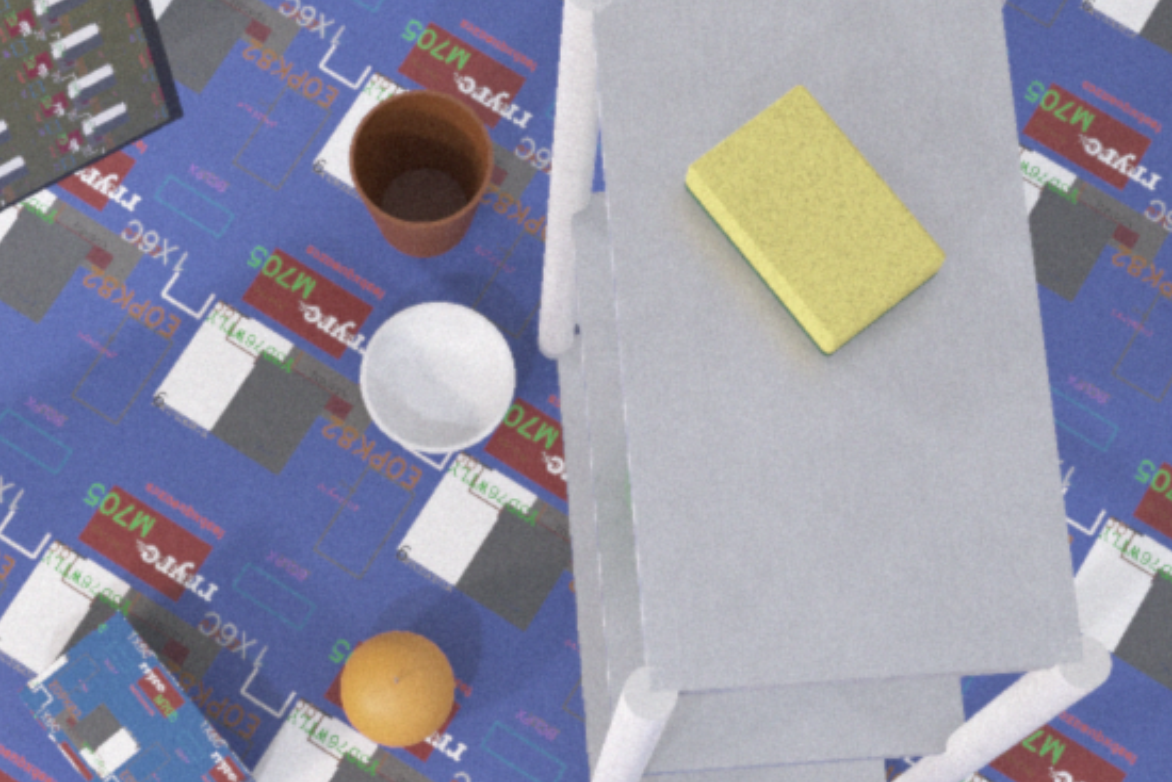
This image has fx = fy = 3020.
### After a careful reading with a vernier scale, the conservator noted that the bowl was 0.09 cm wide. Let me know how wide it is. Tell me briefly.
Roughly 0.09 m. The 0.09 cm figure must have the wrong number or unit.

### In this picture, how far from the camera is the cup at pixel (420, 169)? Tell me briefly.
The cup at pixel (420, 169) sits about 1.92 m away.

